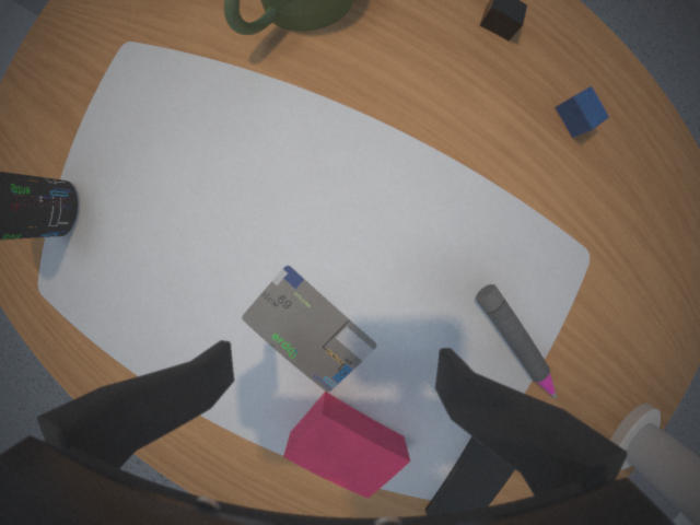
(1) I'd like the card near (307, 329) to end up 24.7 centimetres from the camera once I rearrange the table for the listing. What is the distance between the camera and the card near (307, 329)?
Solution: ~21.4 centimetres
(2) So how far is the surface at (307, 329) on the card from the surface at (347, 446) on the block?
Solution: ~8.9 centimetres
